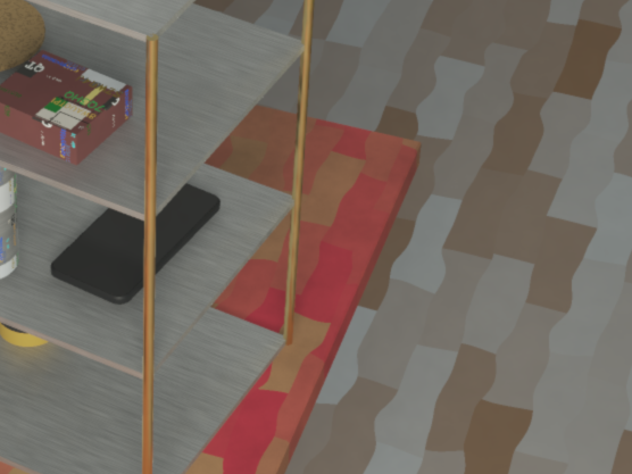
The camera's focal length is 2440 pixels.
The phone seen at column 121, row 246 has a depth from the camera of 1.87 m.
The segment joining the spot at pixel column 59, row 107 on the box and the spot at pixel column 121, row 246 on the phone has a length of 0.18 m.
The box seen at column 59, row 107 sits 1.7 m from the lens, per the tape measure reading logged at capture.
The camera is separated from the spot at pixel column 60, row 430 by 1.92 m.
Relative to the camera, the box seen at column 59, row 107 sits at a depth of 1.7 m.
